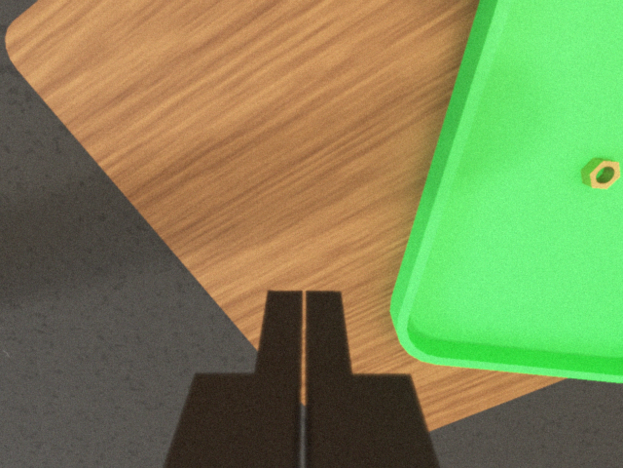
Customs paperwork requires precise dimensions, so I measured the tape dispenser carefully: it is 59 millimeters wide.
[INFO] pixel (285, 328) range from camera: 90 millimeters
